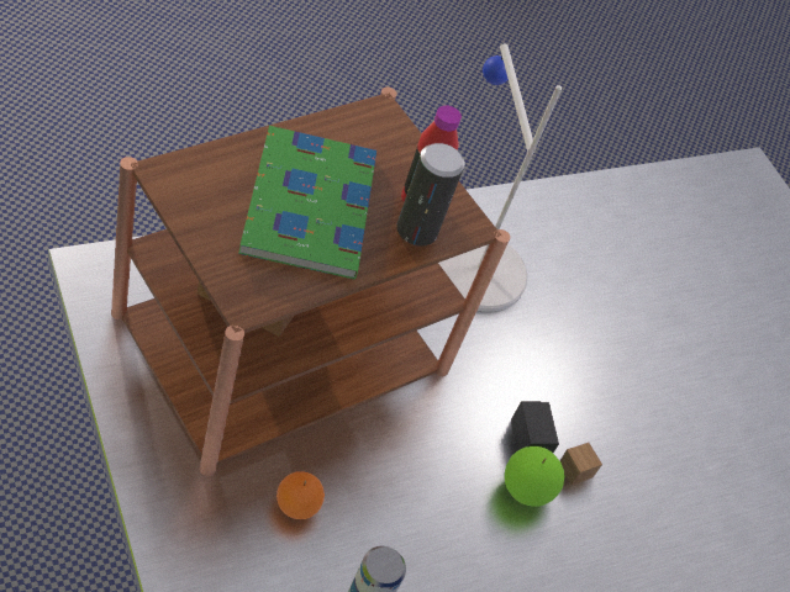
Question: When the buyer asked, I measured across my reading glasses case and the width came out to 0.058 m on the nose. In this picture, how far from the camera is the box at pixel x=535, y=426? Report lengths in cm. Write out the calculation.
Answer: True size ≈ 6.2 cm
Endpoints: (512, 427), (554, 427)
Size in pixels = 554 - 512 = 42 px
Focal length ≈ 1180 px
Distance = focal length · true size / size in pixels = 1180 · 6.2 / 42 = 174.2 cm
